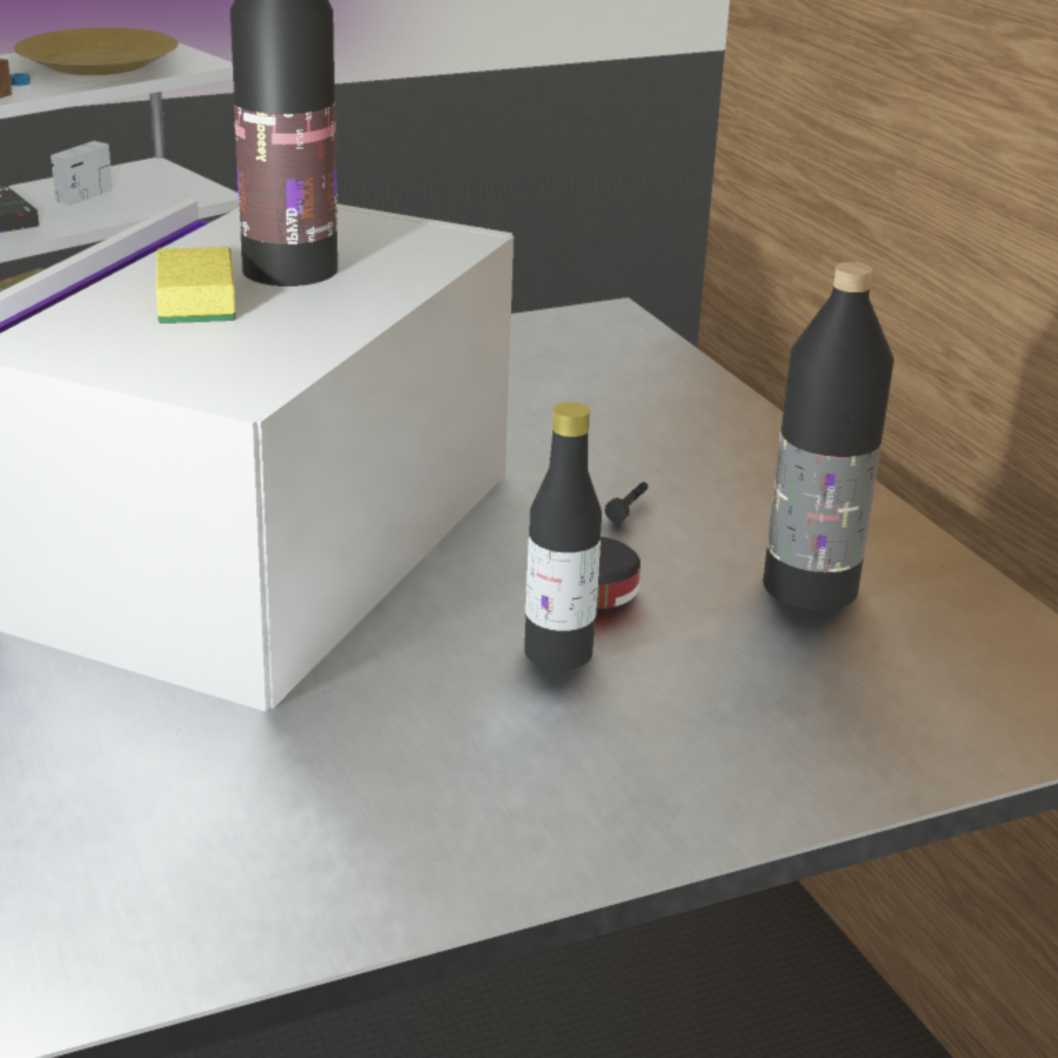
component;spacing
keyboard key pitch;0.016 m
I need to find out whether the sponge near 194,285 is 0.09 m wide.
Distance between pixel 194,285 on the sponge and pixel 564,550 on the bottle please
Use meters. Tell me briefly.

Approximately 0.38 meters.

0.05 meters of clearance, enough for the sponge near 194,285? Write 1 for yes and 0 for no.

0

